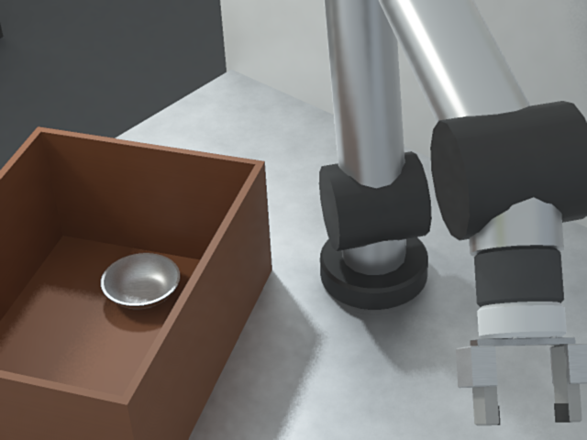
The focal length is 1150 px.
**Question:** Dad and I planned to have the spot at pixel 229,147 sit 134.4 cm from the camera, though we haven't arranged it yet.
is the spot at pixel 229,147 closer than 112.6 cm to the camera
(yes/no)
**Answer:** No

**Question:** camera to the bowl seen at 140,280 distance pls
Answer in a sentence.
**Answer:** Seen from the camera, the bowl seen at 140,280 lies at a depth of 145.2 cm.

